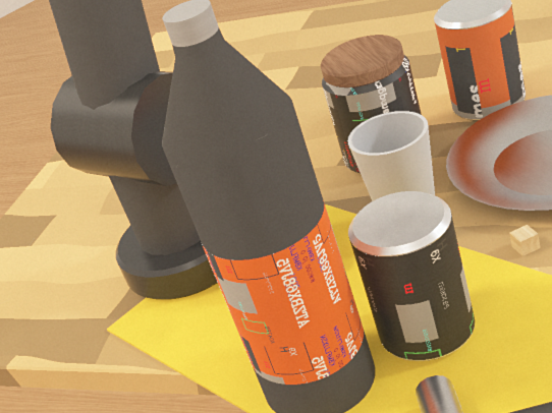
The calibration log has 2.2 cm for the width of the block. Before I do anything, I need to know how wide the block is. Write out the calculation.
Real size ≈ 2.2 cm, as given
No estimate is needed, so the answer is 2.2 cm.
